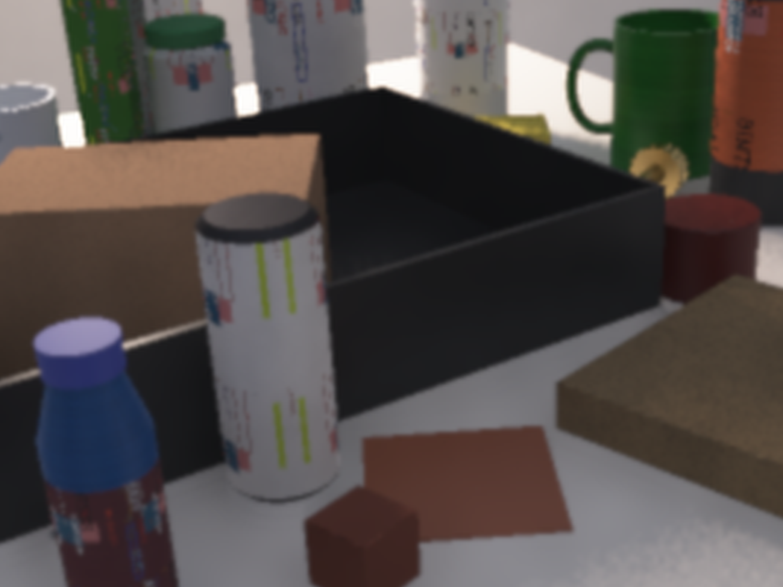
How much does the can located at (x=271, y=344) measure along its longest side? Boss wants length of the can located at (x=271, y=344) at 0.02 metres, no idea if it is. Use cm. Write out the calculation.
Depth ≈ 55.8 cm
Edges: (255, 194), (281, 501)
Size in pixels = √((281 - 255)² + (501 - 194)²) = 308 px
Focal length ≈ 1260 px
Actual size = depth × size in pixels / focal length = 55.8 × 308 / 1260 = 13.6 cm
